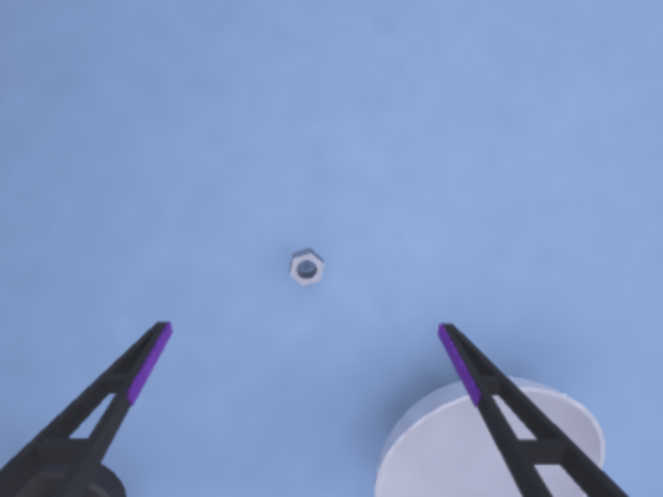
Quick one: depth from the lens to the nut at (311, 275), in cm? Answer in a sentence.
The nut at (311, 275) sits 25.9 cm from the camera.
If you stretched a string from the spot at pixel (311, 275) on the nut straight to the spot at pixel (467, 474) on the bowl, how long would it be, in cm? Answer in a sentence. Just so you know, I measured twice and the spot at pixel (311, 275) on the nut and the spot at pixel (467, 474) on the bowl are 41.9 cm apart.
A string stretched from the spot at pixel (311, 275) on the nut to the spot at pixel (467, 474) on the bowl would measure 41.9 cm.
